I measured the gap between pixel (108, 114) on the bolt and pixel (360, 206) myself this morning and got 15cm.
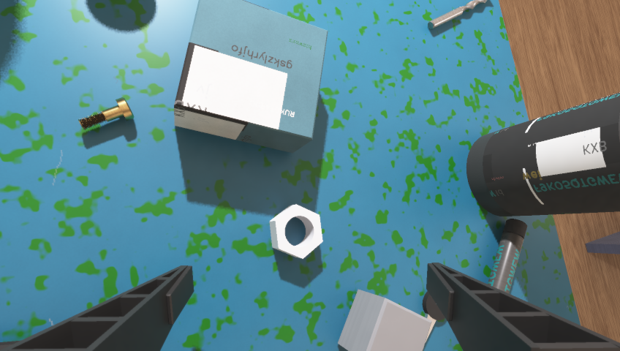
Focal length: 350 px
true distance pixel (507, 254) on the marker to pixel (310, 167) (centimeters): 15.3
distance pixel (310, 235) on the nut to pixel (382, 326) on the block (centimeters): 6.1
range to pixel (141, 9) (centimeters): 19.6
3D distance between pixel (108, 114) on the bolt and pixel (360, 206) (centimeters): 15
